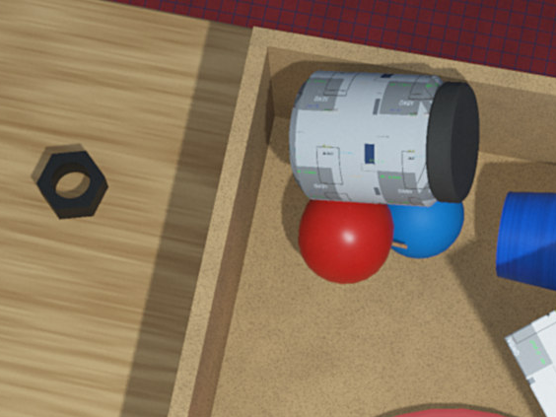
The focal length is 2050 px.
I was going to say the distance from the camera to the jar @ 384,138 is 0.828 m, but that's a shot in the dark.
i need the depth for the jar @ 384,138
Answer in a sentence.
The depth is 1.169 m.

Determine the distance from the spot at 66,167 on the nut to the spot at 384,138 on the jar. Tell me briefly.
Roughly 0.255 m in a straight line.

